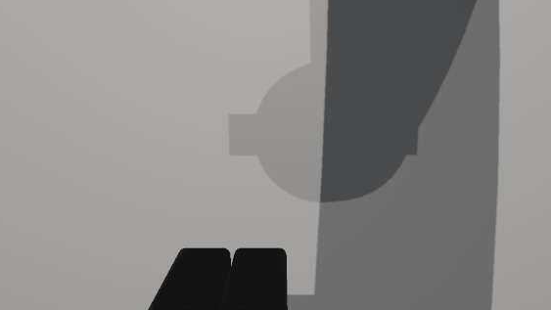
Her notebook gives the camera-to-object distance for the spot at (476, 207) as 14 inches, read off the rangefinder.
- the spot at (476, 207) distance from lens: 14 inches
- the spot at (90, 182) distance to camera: 14.1 inches
